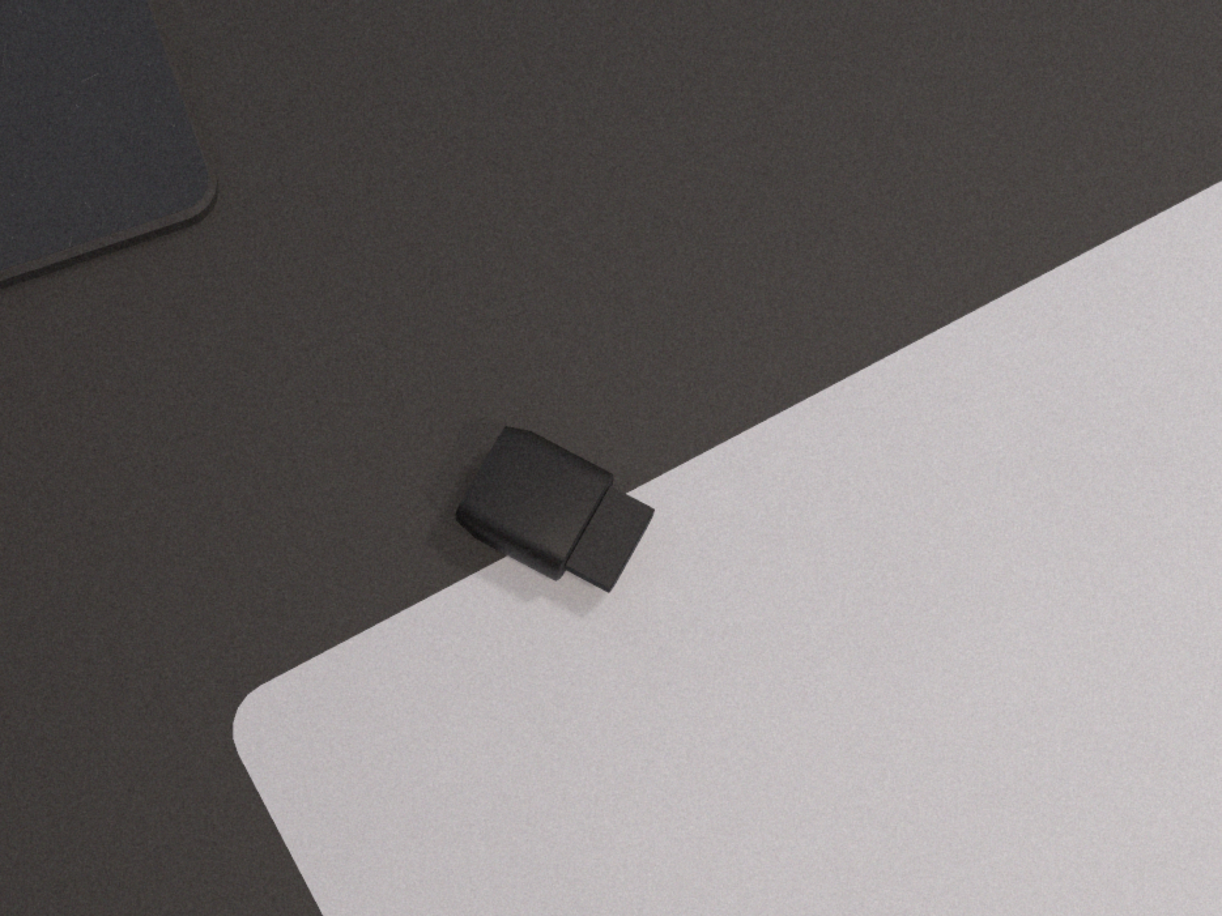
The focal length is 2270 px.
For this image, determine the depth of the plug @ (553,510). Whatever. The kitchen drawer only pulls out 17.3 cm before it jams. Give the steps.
Physical size ≈ 4.3 cm
Opposite edges: (478, 471), (631, 553)
Size in pixels = sqrt((631 - 478)^2 + (553 - 471)^2) = 174 px
Distance = focal length * physical size / size in pixels = 2270 * 4.3 / 174 = 56.1 cm
